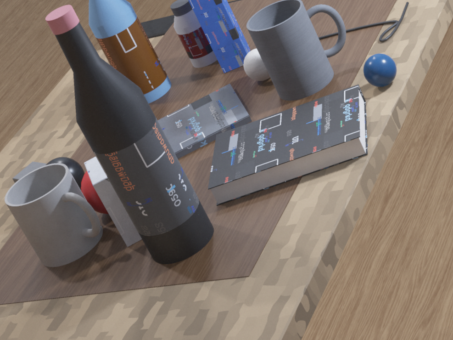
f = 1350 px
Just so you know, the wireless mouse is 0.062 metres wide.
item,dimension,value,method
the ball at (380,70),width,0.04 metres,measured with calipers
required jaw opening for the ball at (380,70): 0.04 metres
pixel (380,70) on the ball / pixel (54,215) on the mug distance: 0.43 metres
